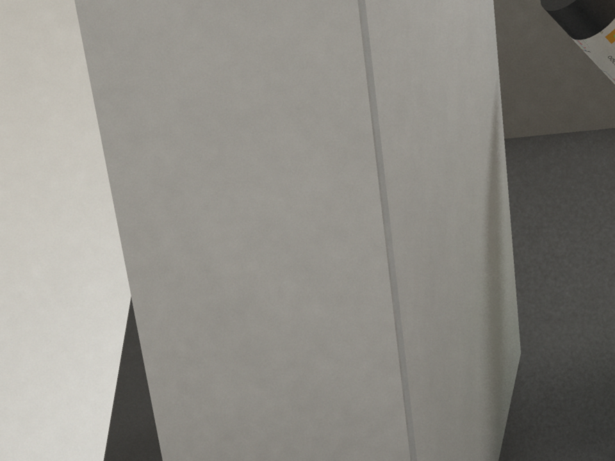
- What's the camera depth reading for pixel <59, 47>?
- approx. 416 cm
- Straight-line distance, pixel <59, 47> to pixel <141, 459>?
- approx. 243 cm
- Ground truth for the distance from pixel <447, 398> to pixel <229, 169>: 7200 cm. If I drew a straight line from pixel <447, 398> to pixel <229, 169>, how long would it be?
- Roughly 31 cm. The 7200 cm figure must have the wrong number or unit.
